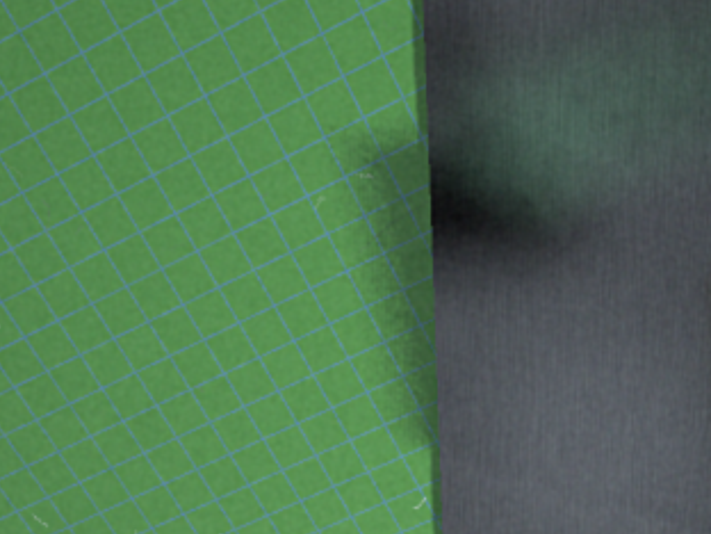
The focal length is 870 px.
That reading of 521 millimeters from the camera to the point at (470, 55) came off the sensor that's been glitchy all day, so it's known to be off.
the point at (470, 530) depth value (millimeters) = 217
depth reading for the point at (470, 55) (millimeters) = 189
